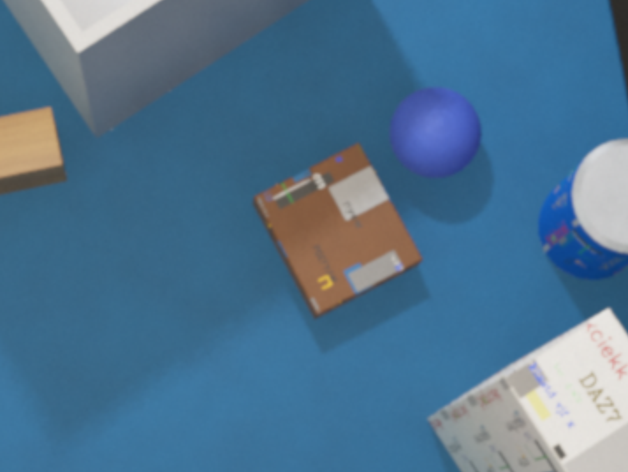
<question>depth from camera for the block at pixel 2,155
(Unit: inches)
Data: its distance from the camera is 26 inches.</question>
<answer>26 inches</answer>
